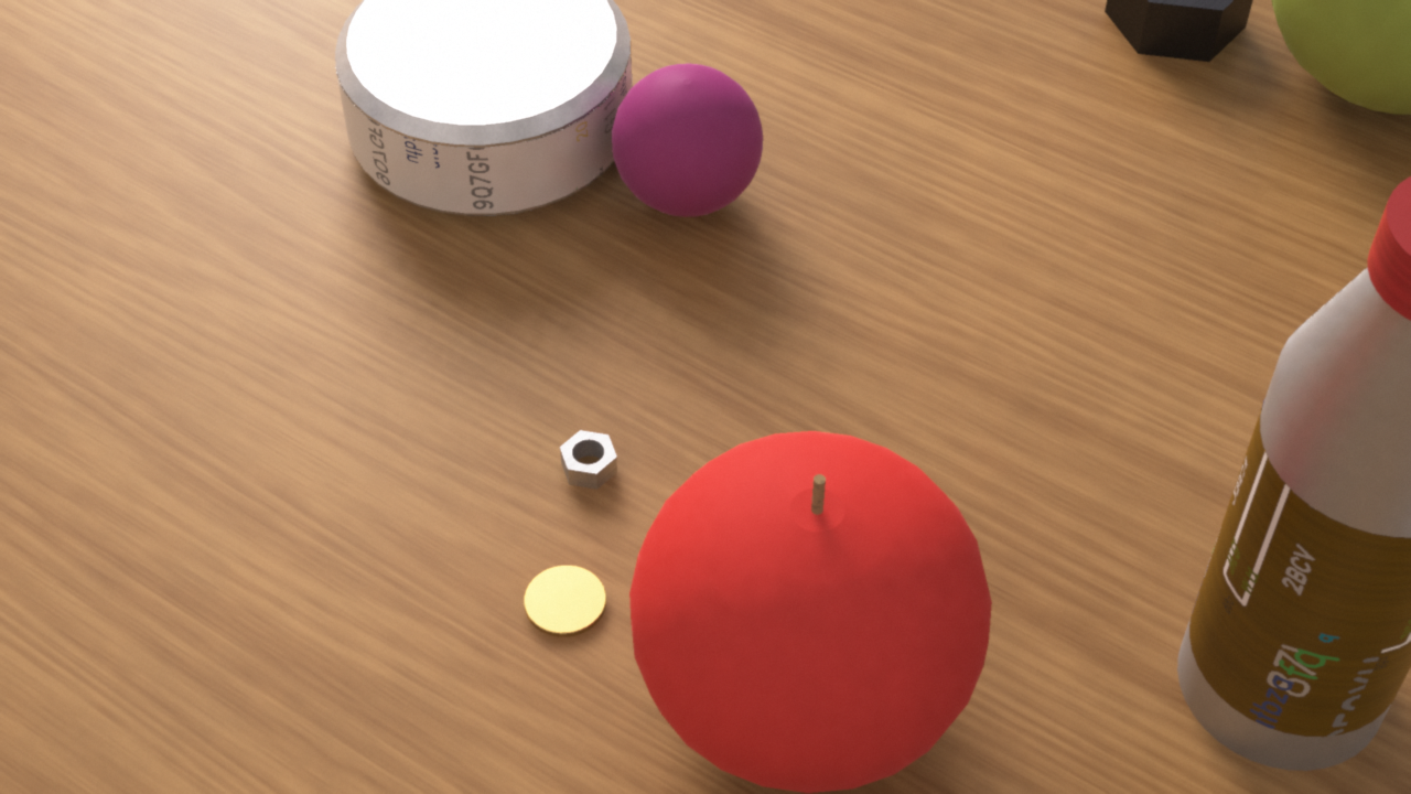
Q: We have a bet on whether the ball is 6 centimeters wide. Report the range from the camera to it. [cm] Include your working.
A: Real size ≈ 4.1 cm
Opposite edges: (612, 140), (762, 140)
Size in the image = 762 - 612 = 150 px
Focal length ≈ 1940 px
Distance from the camera = focal length · real size / size in the image = 1940 · 4.1 / 150 = 53.0 cm
